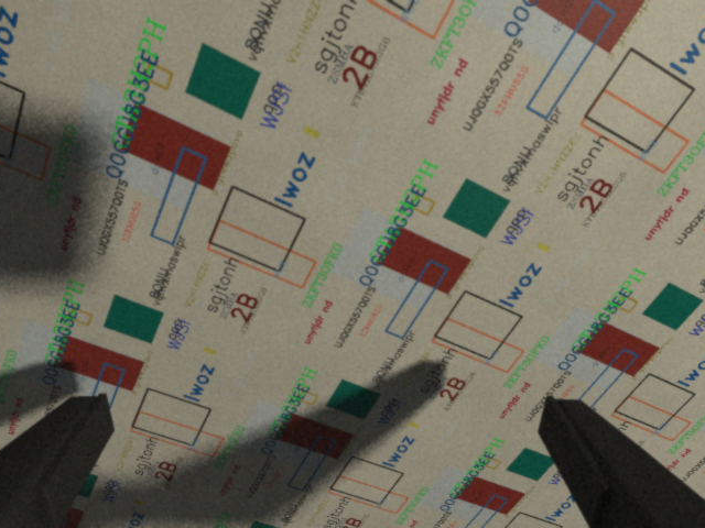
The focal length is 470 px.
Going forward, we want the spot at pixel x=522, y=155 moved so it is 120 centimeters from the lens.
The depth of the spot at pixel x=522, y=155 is 9.8 centimeters.
